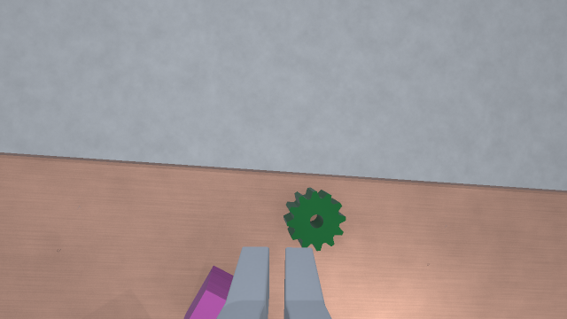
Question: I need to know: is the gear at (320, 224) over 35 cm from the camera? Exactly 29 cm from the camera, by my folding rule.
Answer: No

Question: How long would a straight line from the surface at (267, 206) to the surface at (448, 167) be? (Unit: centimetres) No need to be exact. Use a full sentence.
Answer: The straight-line distance between the surface at (267, 206) and the surface at (448, 167) is 130 cm.

